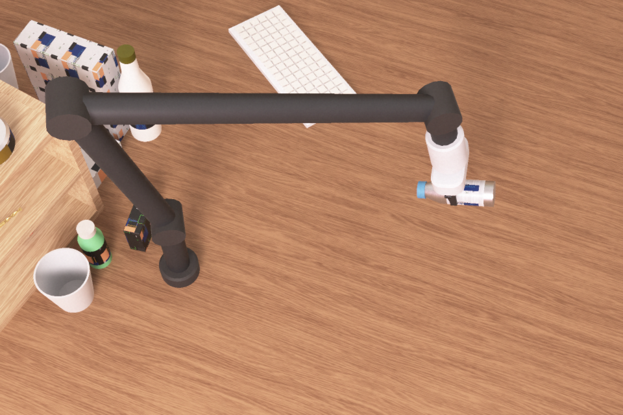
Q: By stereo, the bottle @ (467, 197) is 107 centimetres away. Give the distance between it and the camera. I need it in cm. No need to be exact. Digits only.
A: 107
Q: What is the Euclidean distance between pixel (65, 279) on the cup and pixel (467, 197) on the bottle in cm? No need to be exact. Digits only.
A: 60
